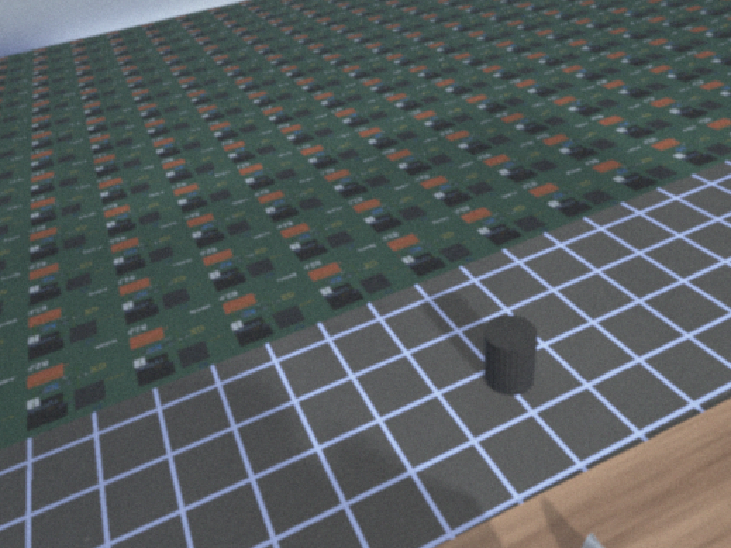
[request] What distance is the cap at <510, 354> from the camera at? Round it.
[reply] 8 inches
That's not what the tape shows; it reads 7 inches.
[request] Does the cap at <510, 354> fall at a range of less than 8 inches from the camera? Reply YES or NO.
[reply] YES
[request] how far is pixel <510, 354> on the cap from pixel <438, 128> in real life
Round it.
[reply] 64 inches
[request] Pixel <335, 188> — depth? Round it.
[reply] 60 inches
